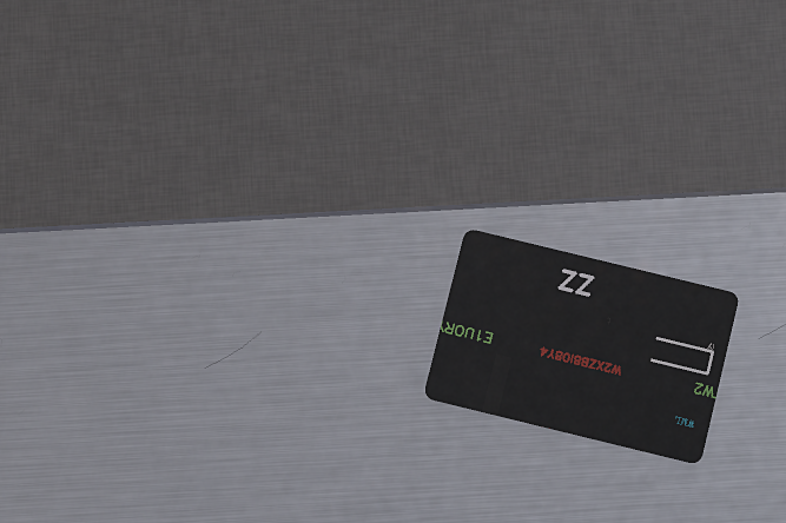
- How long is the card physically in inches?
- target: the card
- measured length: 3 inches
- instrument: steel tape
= 3
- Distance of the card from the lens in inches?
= 30.9
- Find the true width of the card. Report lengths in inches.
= 1.9
